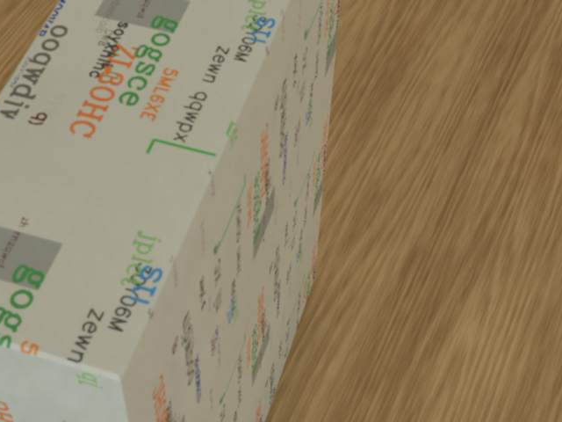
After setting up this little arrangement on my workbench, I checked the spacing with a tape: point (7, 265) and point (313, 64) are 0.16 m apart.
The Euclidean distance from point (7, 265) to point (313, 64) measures 0.16 m.
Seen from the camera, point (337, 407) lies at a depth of 0.502 m.
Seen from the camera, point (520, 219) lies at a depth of 0.572 m.
